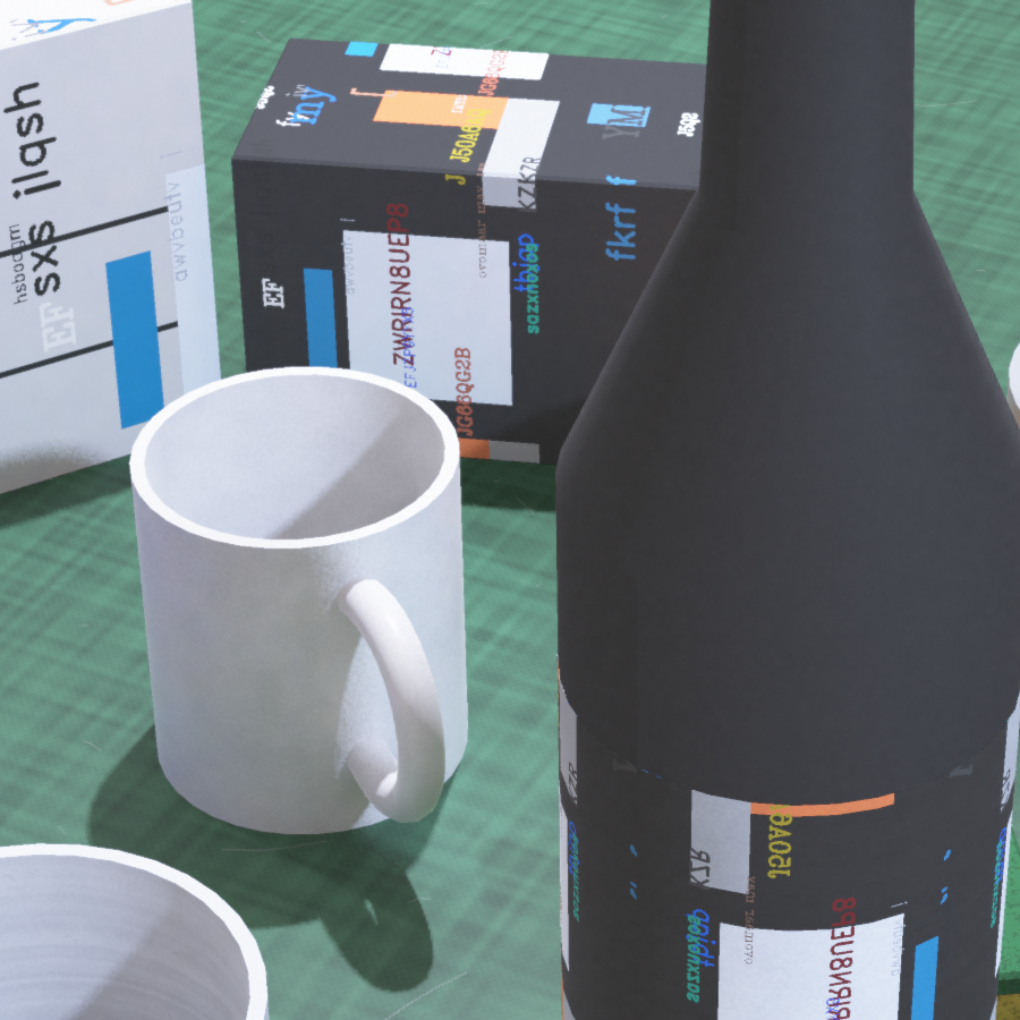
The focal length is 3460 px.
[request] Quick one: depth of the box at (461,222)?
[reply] About 33.4 in
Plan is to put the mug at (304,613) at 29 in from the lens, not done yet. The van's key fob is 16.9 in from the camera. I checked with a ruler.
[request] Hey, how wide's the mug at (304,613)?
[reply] About 2.7 in
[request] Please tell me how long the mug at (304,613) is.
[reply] About 4.1 in
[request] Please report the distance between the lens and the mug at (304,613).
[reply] About 28.8 in
